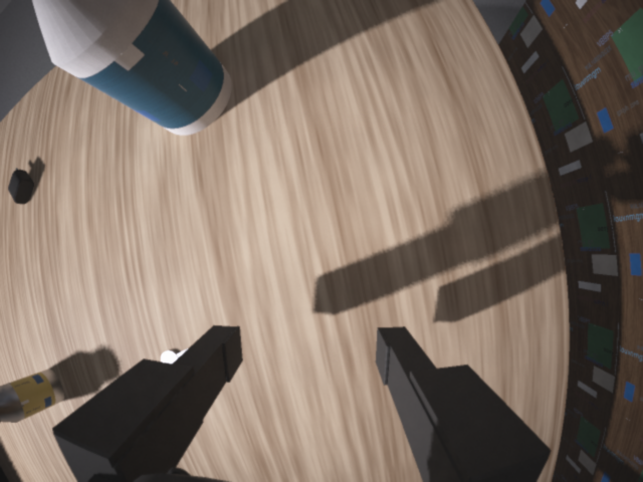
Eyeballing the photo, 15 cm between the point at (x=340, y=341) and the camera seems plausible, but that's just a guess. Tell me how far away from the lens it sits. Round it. ~19 cm
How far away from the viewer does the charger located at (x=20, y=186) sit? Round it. ~22 cm
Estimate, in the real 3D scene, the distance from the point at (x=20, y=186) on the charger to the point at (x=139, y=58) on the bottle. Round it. ~28 cm
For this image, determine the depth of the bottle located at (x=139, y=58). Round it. ~11 cm
